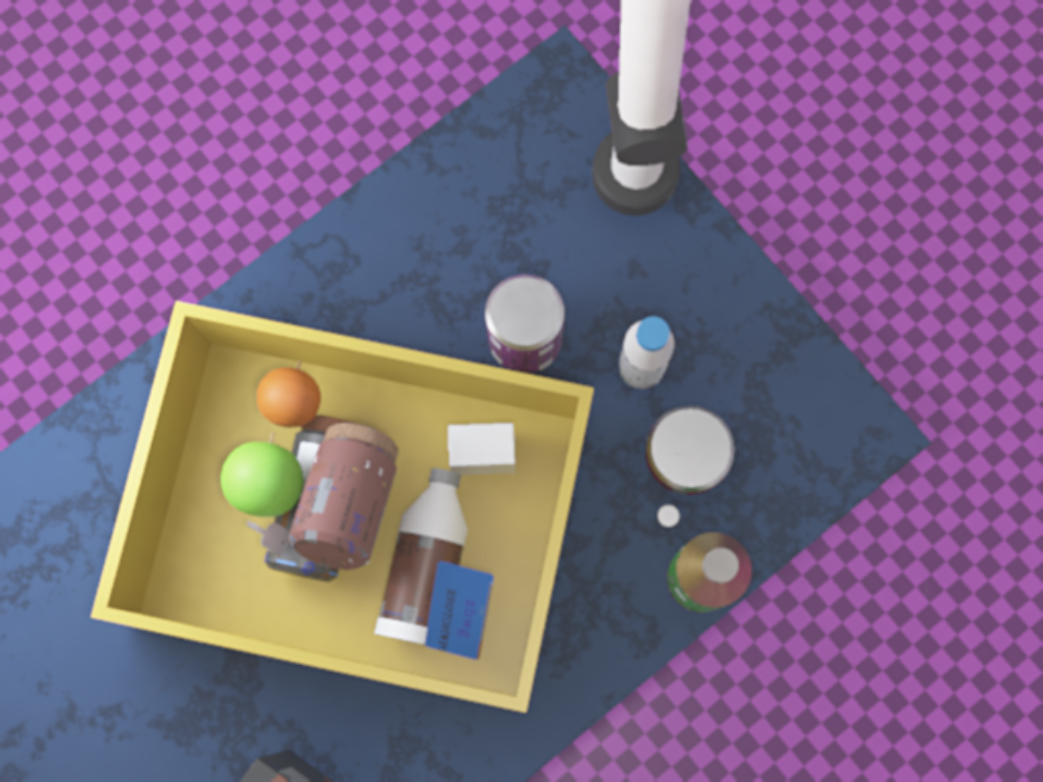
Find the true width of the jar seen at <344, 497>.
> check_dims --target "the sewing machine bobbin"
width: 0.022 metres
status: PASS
0.07 metres

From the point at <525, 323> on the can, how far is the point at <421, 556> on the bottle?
0.24 metres

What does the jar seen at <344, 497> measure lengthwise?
0.13 metres

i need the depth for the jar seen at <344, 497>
1.29 metres

